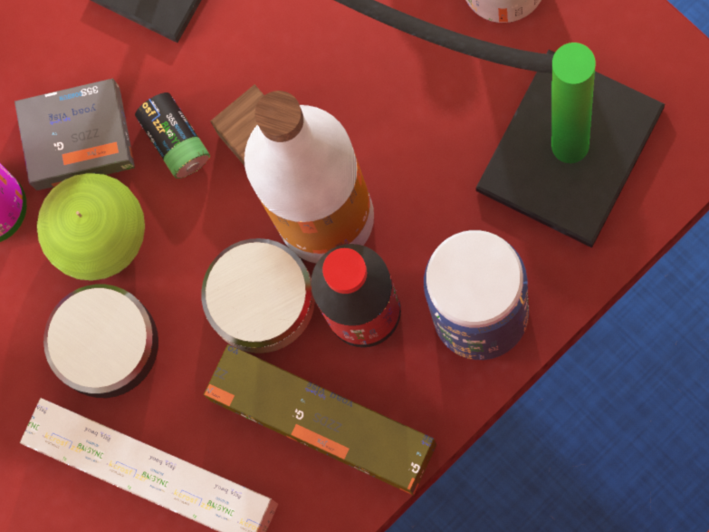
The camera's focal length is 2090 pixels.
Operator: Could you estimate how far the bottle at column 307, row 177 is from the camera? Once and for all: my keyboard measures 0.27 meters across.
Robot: 1.42 meters.
